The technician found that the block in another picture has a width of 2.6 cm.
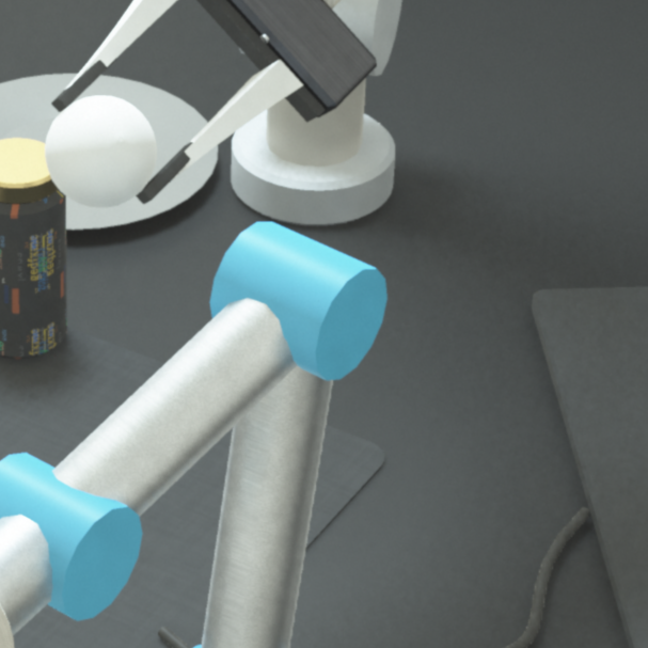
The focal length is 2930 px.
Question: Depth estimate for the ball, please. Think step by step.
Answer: Actual size: about 5.6 cm
Opposite edges: (45, 152), (156, 152)
Size in the image = 156 - 45 = 111 px
Distance from the camera = focal length * actual size / size in the image = 2930 * 5.6 / 111 = 147.8 cm
